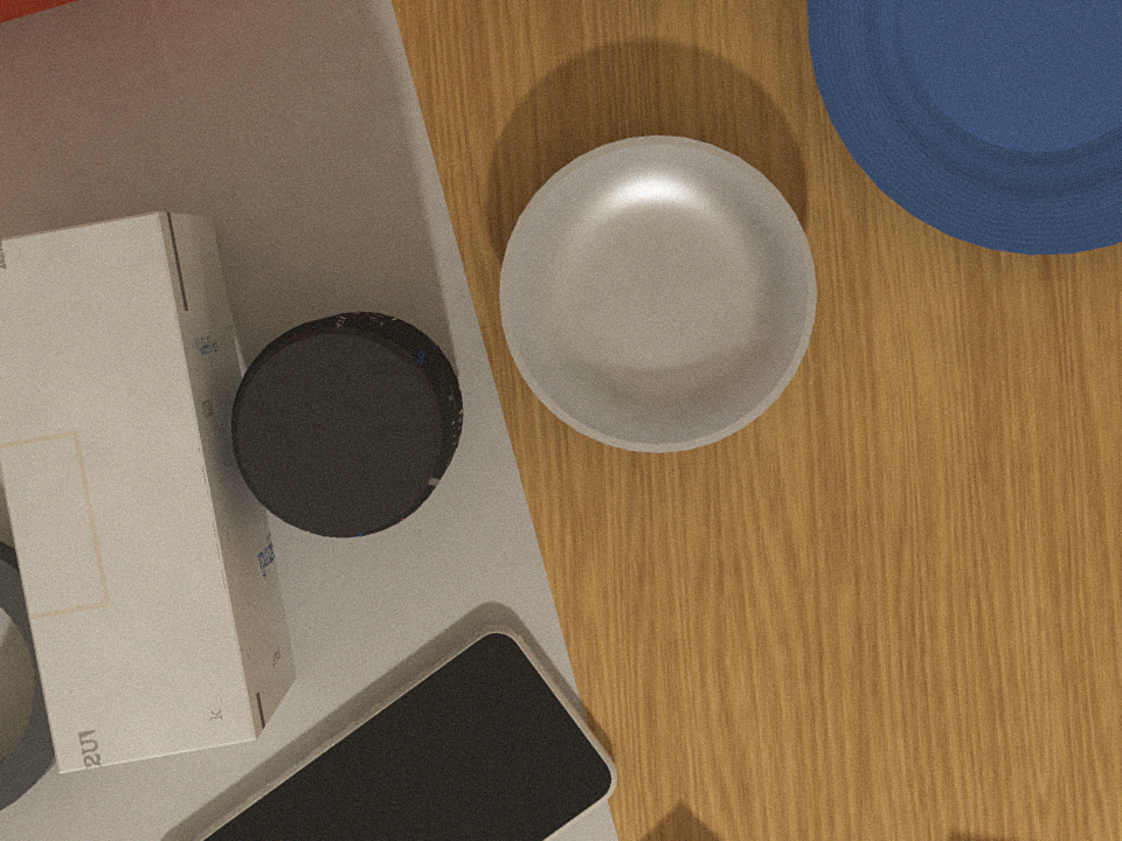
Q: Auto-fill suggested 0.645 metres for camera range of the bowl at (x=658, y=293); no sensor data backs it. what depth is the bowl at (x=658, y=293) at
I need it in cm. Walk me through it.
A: Actual size ≈ 10.8 cm
Endpoints: (546, 405), (769, 182)
Size in pixels = √((769 - 546)² + (405 - 182)²) = 315 px
Focal length ≈ 2250 px
Distance = focal length · actual size / size in pixels = 2250 · 10.8 / 315 = 77.1 cm
